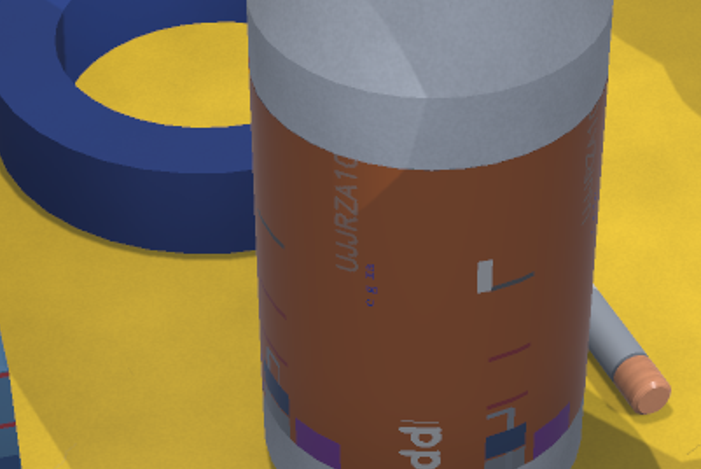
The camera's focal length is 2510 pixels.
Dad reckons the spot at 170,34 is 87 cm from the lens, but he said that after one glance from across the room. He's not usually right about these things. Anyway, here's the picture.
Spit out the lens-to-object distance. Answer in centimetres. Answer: The depth at the spot at 170,34 is 65.3 cm.
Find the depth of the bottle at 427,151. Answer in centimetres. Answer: The distance between the lens and the bottle at 427,151 is 45.1 cm.
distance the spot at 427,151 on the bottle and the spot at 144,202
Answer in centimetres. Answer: In the real scene, the spot at 427,151 on the bottle and the spot at 144,202 are separated by 14.1 cm, point to point.
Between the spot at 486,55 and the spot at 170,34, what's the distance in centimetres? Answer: A straight line from the spot at 486,55 to the spot at 170,34 would be 22.2 cm long.
